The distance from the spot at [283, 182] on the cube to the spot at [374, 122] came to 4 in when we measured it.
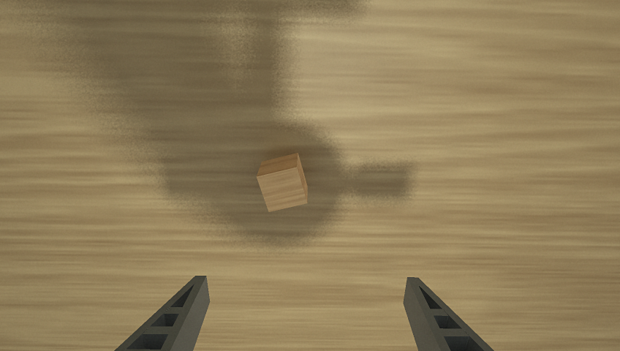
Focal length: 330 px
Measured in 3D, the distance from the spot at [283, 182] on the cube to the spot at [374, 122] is 4 in.
